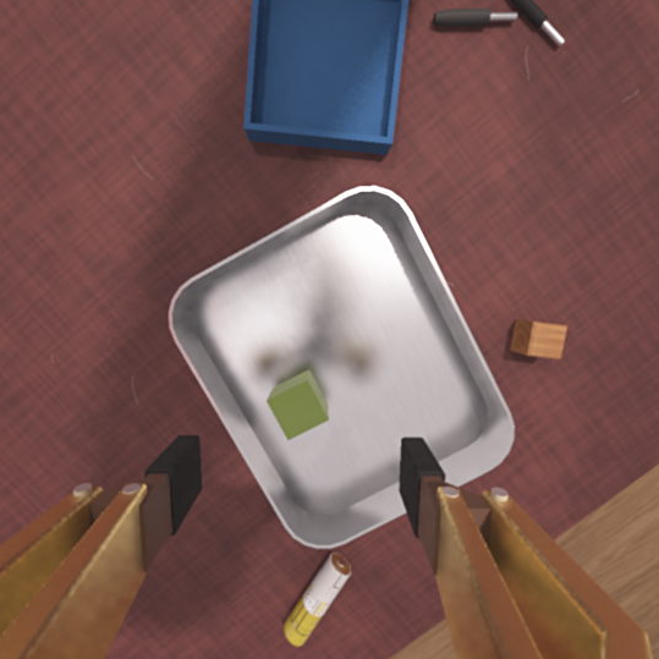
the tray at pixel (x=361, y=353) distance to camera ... 23.5 centimeters
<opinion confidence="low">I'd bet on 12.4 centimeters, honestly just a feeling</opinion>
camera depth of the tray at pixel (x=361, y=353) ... 23.5 centimeters
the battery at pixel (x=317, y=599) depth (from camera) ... 23.9 centimeters
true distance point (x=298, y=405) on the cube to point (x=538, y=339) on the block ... 15.8 centimeters
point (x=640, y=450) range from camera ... 25 centimeters
